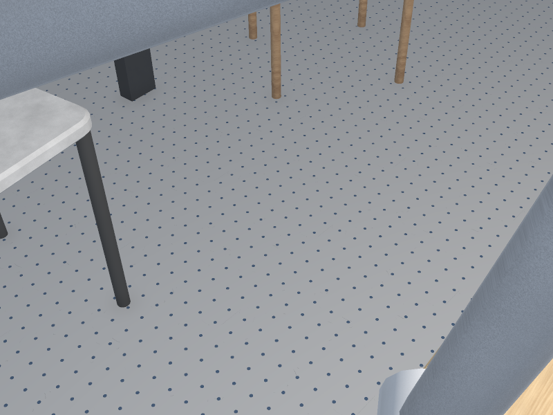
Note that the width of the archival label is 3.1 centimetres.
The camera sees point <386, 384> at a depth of 40.2 centimetres.
